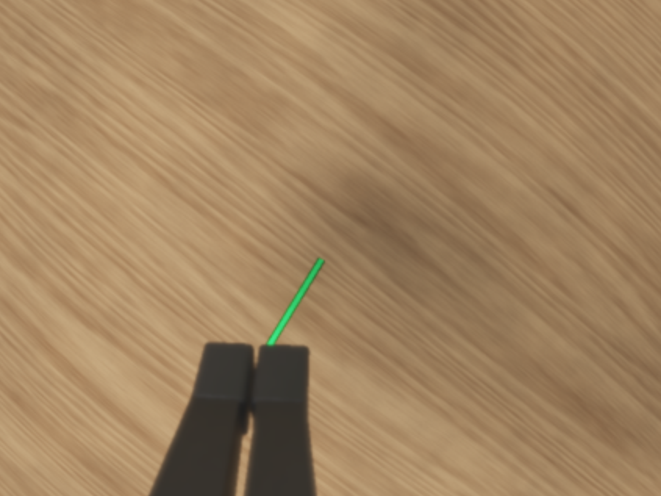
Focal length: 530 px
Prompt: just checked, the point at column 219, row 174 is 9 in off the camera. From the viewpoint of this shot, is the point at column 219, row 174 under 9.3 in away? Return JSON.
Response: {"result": true}

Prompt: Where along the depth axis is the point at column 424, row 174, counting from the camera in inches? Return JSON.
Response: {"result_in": 9}

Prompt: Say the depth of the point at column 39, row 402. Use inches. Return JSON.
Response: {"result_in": 9}

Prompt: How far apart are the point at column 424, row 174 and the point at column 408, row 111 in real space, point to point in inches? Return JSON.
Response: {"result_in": 1.1}

